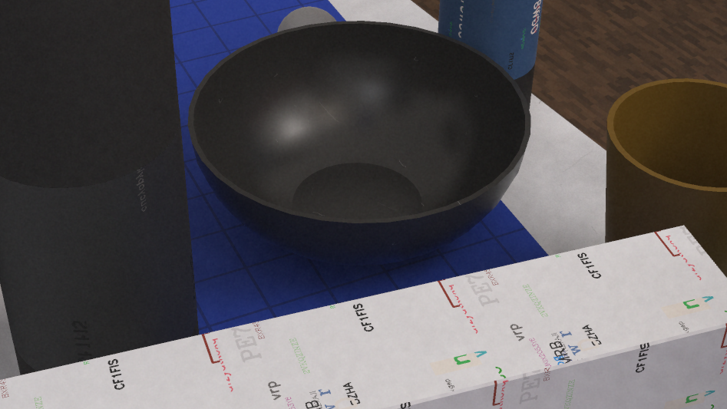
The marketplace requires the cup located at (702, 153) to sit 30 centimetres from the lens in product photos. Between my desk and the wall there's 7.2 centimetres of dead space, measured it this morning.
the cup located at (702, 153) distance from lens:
68 centimetres
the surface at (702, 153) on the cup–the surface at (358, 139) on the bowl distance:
20.6 centimetres
